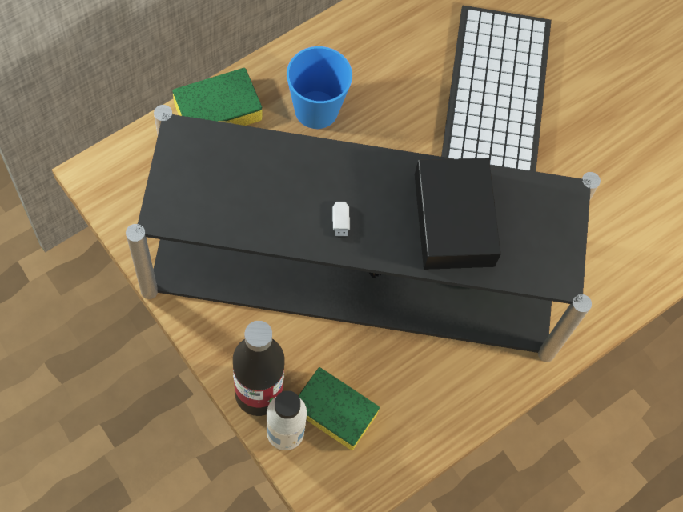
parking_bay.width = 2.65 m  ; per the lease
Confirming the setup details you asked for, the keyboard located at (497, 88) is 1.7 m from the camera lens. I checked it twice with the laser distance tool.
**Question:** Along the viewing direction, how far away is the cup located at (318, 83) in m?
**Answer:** 1.68

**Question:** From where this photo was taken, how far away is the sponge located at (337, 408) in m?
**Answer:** 1.49

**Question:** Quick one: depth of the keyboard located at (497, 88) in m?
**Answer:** 1.7

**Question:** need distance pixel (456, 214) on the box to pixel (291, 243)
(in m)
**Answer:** 0.19

